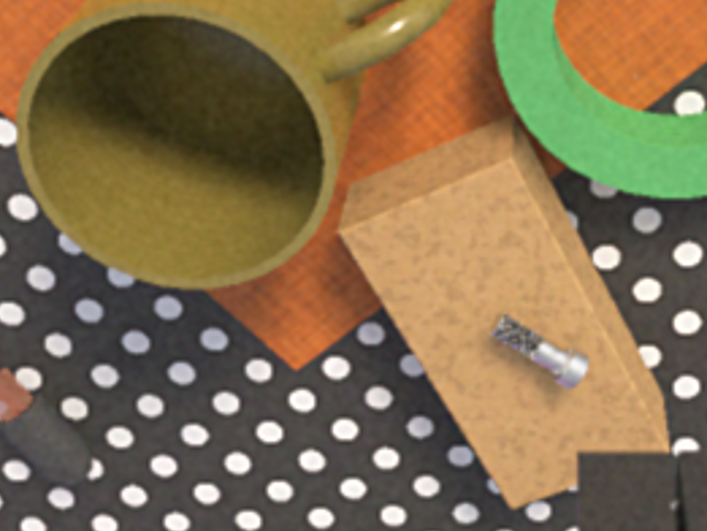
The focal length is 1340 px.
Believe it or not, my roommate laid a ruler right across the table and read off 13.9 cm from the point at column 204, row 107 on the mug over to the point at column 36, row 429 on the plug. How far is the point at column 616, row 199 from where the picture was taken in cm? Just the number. 43
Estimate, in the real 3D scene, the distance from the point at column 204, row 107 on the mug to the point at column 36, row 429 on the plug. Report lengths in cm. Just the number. 13.9
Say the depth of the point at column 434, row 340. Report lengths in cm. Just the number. 42.5
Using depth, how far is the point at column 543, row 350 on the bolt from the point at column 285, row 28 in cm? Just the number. 13.3
